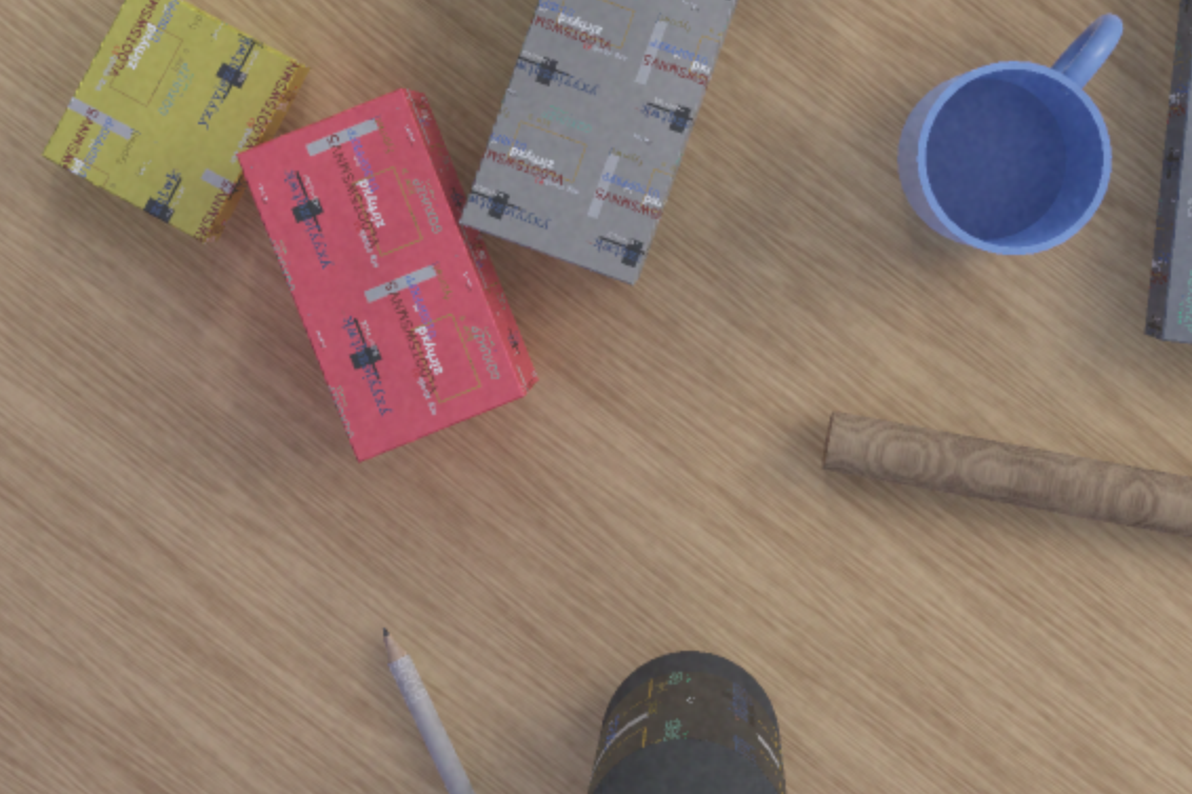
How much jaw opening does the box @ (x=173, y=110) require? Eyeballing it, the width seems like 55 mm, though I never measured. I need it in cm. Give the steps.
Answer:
Depth ≈ 95.3 cm
Edges: (89, 65), (245, 149)
Size in pixels = √((245 - 89)² + (149 - 65)²) = 177 px
Focal length ≈ 2300 px
Actual size = depth · size in pixels / focal length = 95.3 · 177 / 2300 = 7.3 cm
